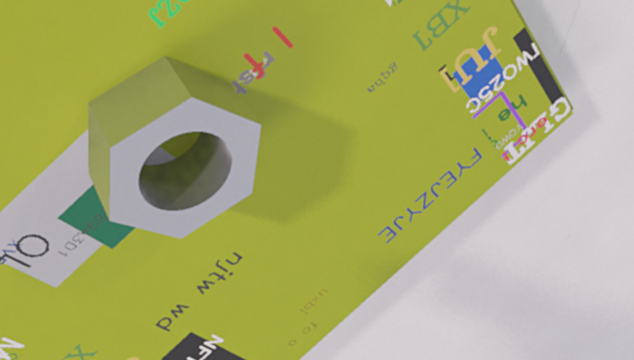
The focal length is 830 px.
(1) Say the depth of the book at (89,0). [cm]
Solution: about 12.7cm
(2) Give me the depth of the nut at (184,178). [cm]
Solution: about 15cm
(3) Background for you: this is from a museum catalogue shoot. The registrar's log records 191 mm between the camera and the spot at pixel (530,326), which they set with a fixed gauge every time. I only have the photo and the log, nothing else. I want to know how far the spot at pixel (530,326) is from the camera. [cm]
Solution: 19.1cm
